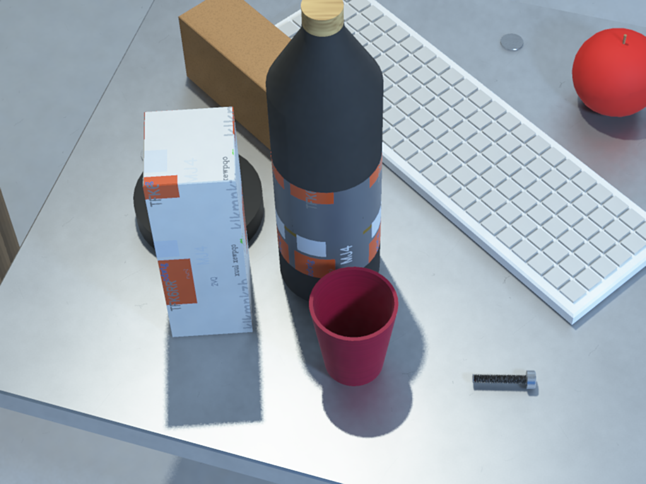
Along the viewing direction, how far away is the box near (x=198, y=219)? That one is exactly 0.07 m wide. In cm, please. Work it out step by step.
Physical size = 7.0 cm, as given
Edge pixels: (151, 227), (244, 217)
Apparent size = √((244 − 151)² + (227 − 217)²) = 94 px
Focal length ≈ 1410 px
Distance from the camera = focal length × physical size / apparent size = 1410 × 7.0 / 94 = 105.0 cm
